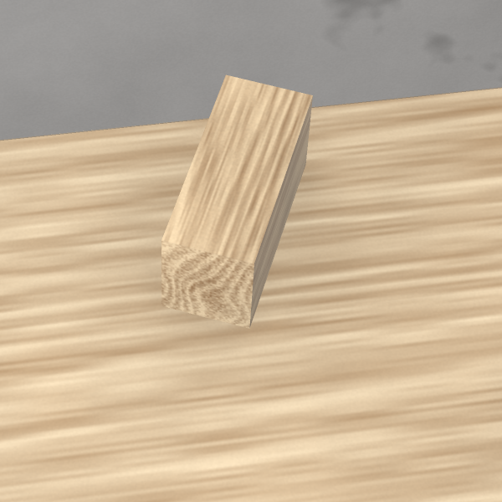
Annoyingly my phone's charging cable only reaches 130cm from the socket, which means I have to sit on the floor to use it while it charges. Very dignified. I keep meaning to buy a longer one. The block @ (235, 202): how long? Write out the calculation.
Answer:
Depth ≈ 48.4 cm
Edge pixels: (195, 313), (273, 86)
Size in pixels = √((273 - 195)² + (313 - 86)²) = 240 px
Focal length ≈ 1870 px
True size = depth · size in pixels / focal length = 48.4 · 240 / 1870 = 6.2 cm
